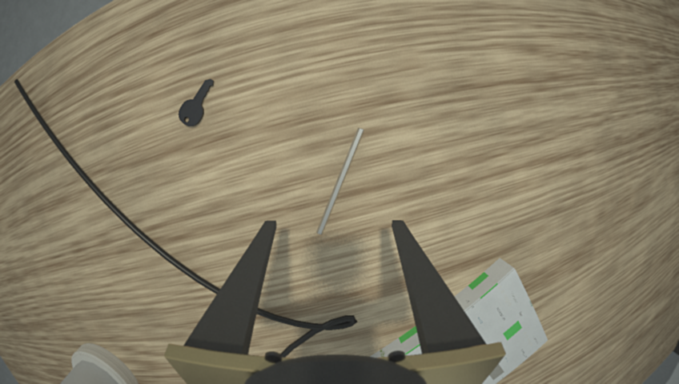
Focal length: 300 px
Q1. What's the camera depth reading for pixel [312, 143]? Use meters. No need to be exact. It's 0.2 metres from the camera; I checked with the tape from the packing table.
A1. Using the given value, 0.2 metres.

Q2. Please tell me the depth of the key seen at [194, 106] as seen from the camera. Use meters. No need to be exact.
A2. 0.18 metres from the camera.

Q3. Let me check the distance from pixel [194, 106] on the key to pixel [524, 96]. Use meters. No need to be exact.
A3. 0.25 metres

